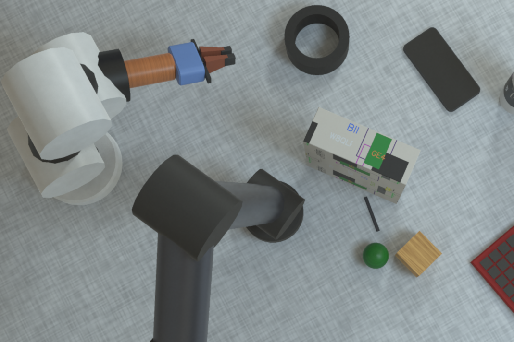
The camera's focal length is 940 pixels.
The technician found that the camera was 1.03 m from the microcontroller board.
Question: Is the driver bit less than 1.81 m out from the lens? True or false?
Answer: True

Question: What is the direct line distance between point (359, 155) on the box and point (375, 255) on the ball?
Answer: 0.22 m

